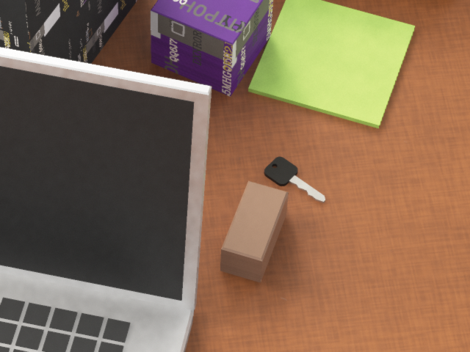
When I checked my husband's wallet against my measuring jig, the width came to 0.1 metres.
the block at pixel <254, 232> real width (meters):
0.04
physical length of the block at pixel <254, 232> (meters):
0.07
